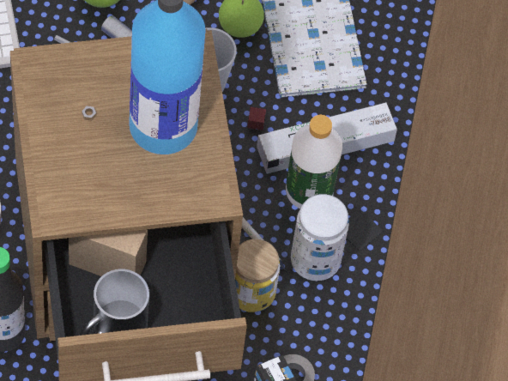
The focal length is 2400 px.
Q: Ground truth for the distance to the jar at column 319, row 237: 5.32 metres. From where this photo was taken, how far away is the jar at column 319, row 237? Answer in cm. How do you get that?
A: Distance from the camera ~ 532.0 cm (as stated)
No estimate is needed, so the answer is 532.0 cm.
